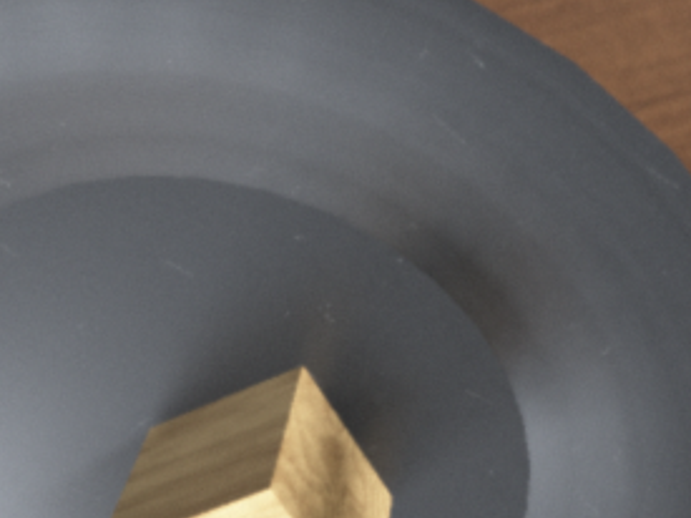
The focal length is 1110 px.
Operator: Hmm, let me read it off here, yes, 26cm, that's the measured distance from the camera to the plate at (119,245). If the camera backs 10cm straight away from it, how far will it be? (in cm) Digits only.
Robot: 36
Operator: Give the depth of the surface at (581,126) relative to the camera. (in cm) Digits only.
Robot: 20.8
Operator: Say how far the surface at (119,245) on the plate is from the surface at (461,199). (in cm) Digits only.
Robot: 8.1
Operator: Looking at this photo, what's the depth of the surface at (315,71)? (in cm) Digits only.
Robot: 21.9
